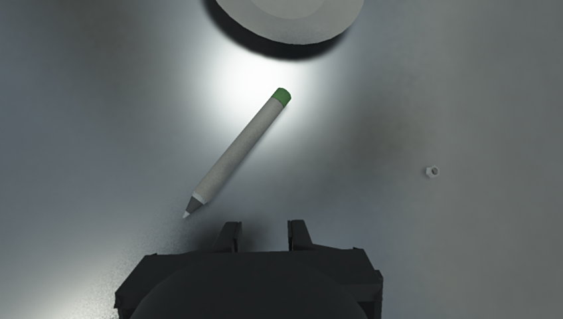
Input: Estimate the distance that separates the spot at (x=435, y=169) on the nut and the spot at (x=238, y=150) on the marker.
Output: ~178mm
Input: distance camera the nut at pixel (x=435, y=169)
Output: ~274mm
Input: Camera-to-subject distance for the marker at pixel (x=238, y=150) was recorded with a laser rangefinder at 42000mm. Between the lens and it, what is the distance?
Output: It looks closer to 225mm, so I'd double-check that 42000mm.
